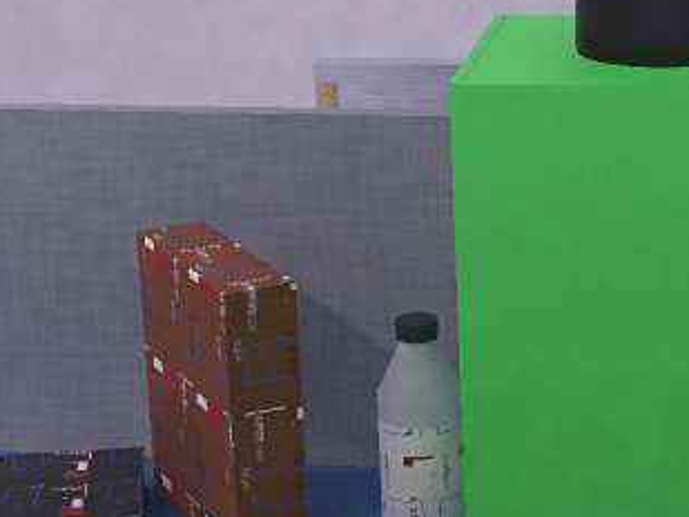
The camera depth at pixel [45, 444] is 2.11m.
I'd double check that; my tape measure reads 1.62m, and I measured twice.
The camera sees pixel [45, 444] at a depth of 1.62m.
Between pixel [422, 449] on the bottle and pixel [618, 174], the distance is 0.29m.
